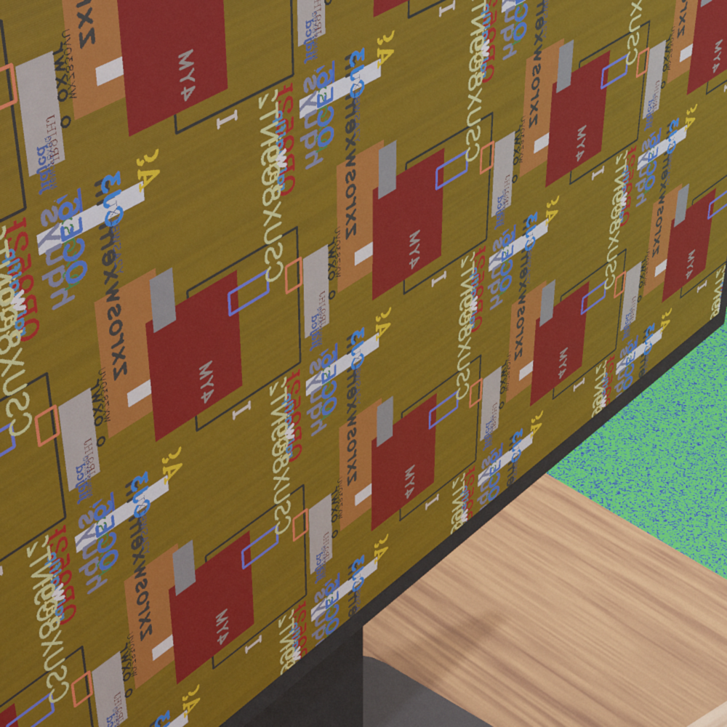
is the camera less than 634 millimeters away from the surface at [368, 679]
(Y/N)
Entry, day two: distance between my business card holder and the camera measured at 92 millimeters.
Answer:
N
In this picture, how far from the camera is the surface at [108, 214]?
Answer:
approximately 464 millimeters
